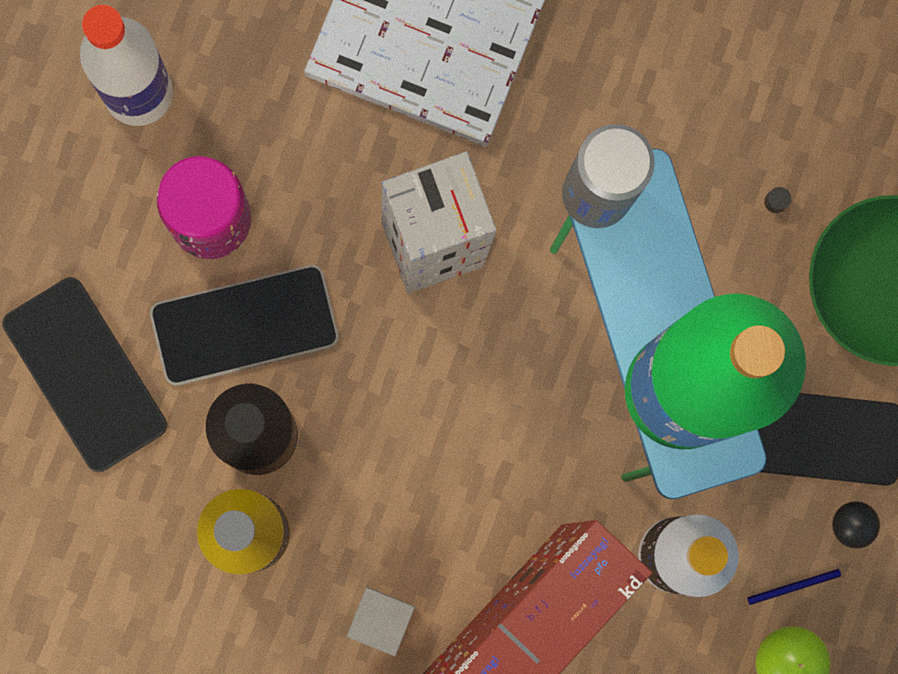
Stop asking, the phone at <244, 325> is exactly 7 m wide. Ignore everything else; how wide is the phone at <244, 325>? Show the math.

7 m can't be right, so I'll go by the picture.
Depth ≈ 176.3 cm
Edges: (234, 284), (254, 366)
Span in pixels = √((254 − 234)² + (366 − 284)²) = 84 px
Focal length ≈ 2080 px
Physical span = depth × span in pixels / focal length = 176.3 × 84 / 2080 = 7.1 cm
